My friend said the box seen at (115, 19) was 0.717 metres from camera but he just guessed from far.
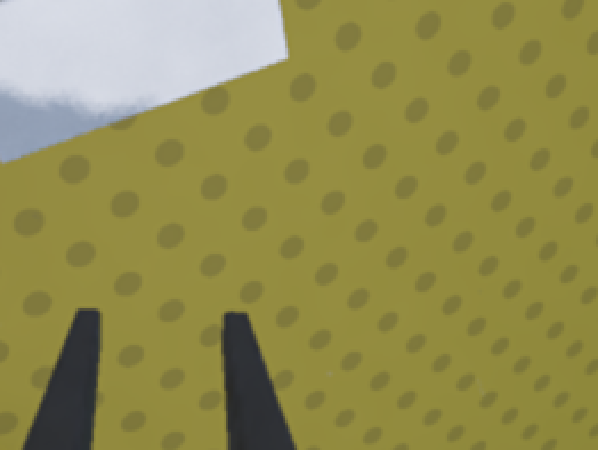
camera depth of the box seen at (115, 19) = 0.198 metres
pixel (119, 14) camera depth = 0.198 metres
